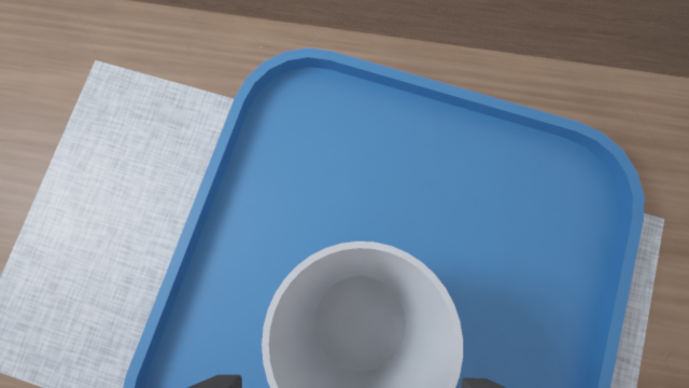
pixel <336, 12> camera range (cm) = 125.6
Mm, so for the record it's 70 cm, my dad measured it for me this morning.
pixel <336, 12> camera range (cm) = 70
